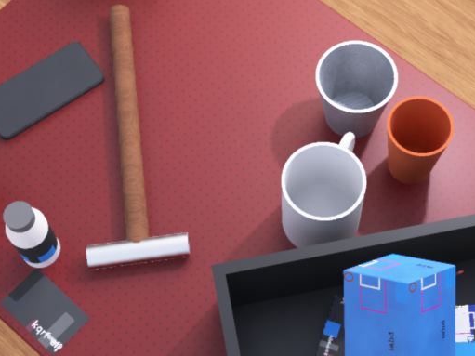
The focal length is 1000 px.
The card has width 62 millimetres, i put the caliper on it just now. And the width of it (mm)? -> 62 millimetres.
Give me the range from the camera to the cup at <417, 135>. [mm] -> Approximately 1340 millimetres.
